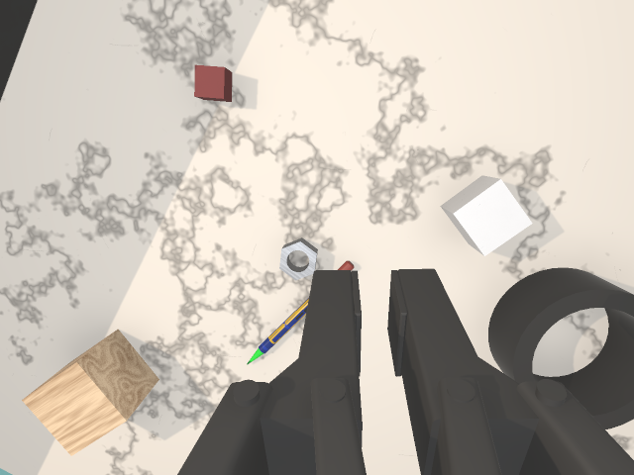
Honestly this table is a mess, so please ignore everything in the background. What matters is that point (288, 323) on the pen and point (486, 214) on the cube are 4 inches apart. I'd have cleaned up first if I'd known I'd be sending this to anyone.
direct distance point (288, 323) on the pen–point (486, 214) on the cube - 4 inches
